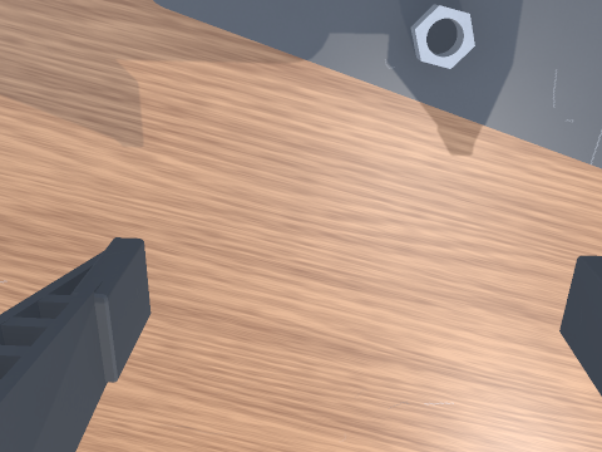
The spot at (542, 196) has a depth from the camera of 7.8 inches.
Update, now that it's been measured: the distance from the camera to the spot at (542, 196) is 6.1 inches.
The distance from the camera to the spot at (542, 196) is 6.1 inches.
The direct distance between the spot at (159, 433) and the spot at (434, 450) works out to 3.5 inches.
